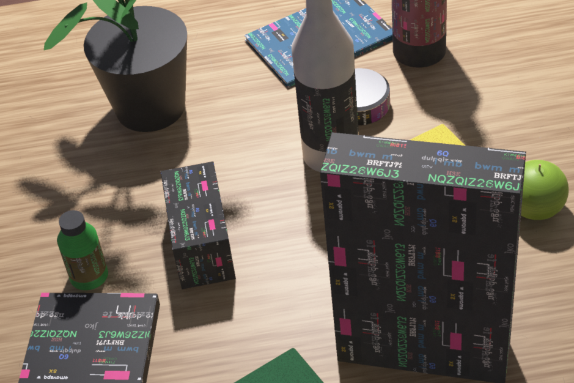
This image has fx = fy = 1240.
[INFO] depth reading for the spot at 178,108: 1702 mm
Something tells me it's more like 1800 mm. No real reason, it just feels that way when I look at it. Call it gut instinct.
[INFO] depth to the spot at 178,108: 1702 mm
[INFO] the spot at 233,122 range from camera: 1705 mm
